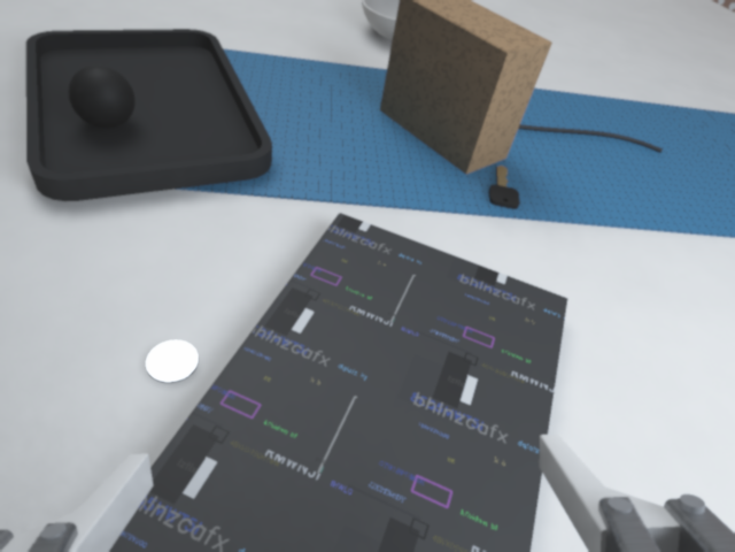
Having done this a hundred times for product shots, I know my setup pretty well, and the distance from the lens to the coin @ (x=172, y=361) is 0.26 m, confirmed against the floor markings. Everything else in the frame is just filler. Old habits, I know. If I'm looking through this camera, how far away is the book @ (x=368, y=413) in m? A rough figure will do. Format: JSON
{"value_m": 0.24}
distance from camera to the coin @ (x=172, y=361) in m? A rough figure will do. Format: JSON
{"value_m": 0.26}
